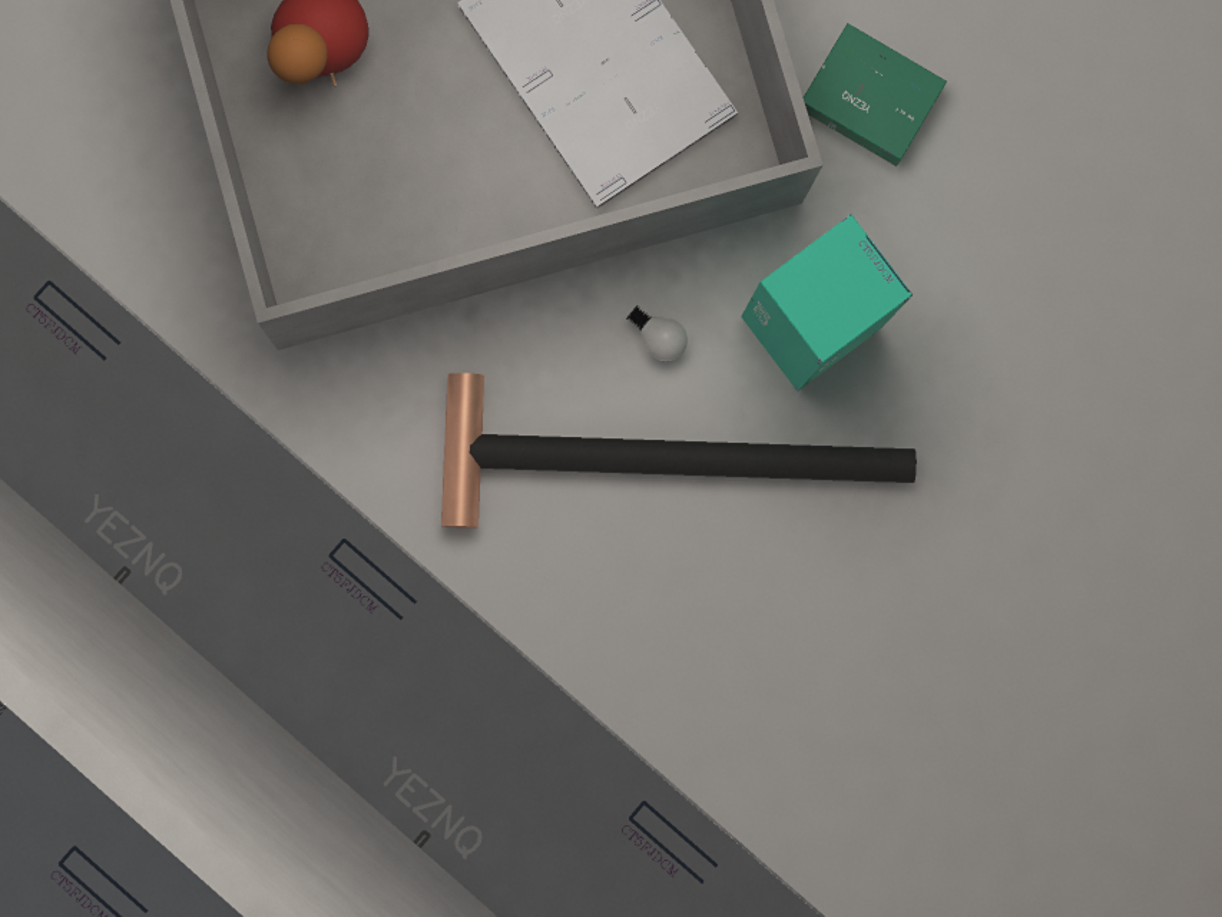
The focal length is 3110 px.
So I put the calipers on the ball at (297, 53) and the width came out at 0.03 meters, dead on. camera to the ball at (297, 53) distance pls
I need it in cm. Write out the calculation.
Physical size = 3.0 cm (from the question)
Endpoints: (276, 32), (319, 75)
Apparent size = √((319 - 276)² + (75 - 32)²) = 61 px
Depth = focal length · physical size / apparent size = 3110 · 3.0 / 61 = 153.0 cm
